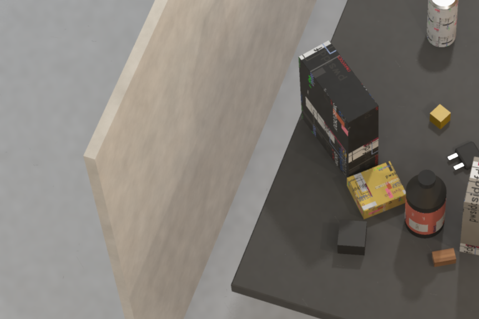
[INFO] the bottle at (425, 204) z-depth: 3.44 m
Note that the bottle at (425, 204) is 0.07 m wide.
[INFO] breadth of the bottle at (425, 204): 0.07 m
